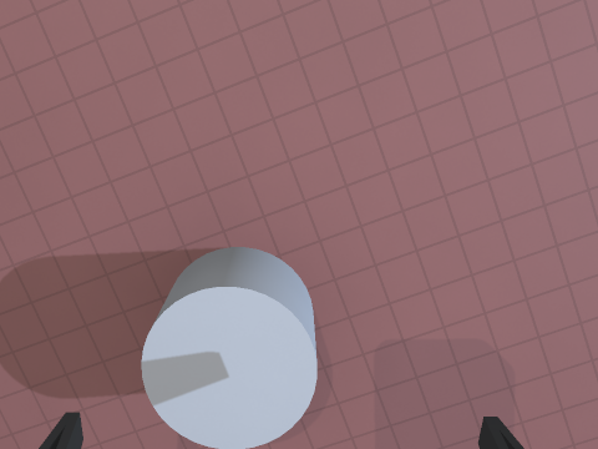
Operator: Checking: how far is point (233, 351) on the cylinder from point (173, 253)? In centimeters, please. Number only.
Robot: 5.2
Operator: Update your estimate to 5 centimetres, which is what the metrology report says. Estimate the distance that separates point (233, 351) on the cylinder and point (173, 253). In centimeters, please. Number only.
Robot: 5
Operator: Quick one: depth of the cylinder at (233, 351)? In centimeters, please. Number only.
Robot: 20.1
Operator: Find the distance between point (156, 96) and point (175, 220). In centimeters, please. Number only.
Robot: 4
